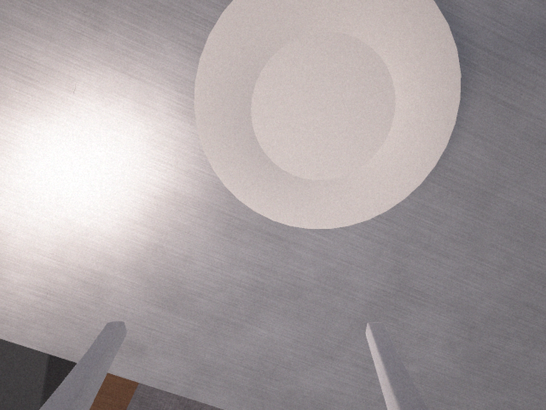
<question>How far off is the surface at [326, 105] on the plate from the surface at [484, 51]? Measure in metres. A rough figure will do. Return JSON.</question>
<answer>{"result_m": 0.12}</answer>
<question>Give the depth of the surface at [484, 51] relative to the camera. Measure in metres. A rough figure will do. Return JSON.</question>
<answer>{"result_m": 0.22}</answer>
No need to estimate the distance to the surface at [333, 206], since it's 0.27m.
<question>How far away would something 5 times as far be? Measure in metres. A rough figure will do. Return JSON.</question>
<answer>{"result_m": 1.35}</answer>
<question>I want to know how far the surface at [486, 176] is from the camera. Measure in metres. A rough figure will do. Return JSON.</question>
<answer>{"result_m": 0.26}</answer>
